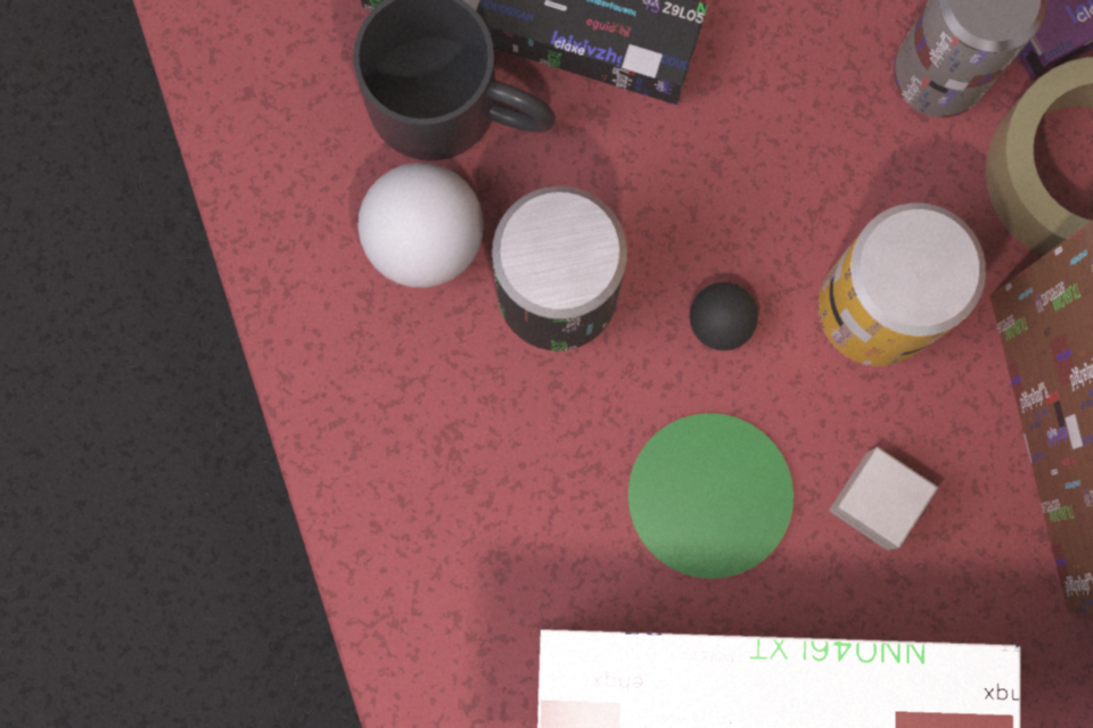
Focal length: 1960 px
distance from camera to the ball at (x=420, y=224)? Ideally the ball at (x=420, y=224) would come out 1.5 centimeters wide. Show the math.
True span: about 6.4 cm
Edge pixels: (359, 225), (482, 225)
Span in the image = 482 - 359 = 123 px
Distance = focal length * true span / span in the image = 1960 * 6.4 / 123 = 102.0 cm
